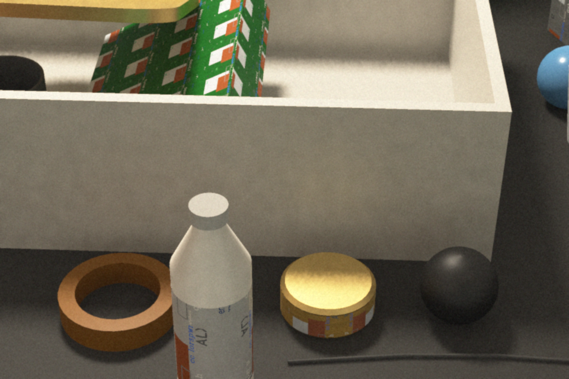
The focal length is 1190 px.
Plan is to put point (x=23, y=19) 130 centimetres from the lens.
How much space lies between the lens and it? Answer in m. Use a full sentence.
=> Measured from the camera, point (x=23, y=19) is 1.433 metres away.
